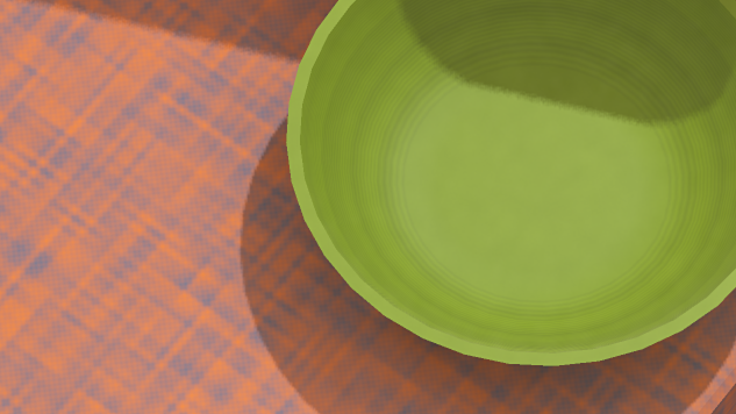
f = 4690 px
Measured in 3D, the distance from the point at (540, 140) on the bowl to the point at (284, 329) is 7.4cm.
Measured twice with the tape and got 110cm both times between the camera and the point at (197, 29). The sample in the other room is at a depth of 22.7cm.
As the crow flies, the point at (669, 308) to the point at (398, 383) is 6.4cm.
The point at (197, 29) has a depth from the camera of 110cm.
